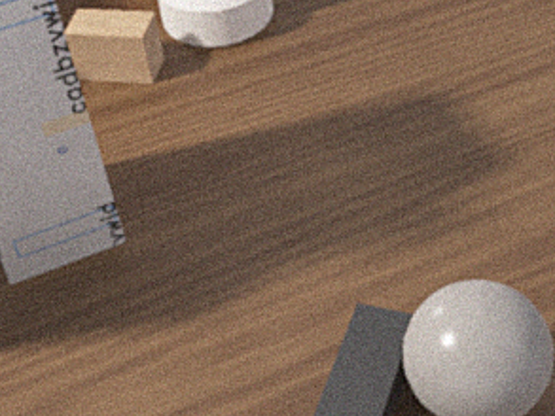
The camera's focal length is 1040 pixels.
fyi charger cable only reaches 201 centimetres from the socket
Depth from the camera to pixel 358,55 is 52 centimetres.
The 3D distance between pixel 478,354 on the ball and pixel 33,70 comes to 18.3 centimetres.
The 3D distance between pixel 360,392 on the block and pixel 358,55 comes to 22.1 centimetres.
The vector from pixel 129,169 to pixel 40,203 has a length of 7.2 centimetres.
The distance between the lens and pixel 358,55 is 52 centimetres.
